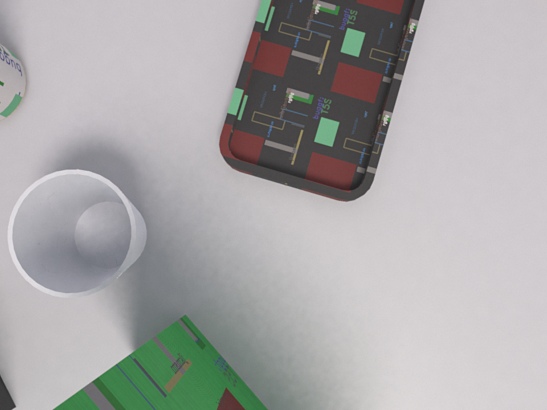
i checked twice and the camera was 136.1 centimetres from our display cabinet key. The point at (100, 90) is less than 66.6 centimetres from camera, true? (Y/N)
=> Y.
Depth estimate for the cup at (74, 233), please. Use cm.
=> 42.6 centimetres.
